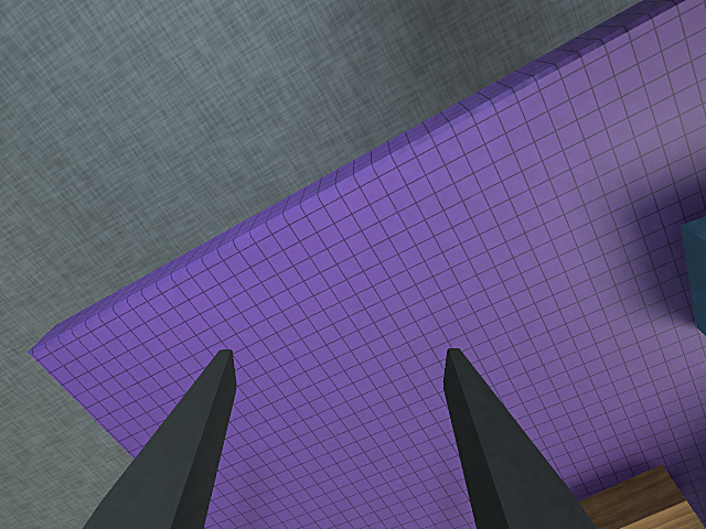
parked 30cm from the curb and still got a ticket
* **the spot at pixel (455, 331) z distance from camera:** 24.6cm
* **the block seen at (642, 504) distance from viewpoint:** 27.2cm
